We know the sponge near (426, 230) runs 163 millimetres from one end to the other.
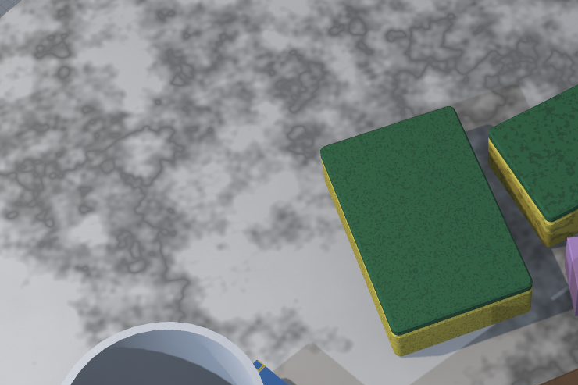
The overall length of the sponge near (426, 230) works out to 163 millimetres.
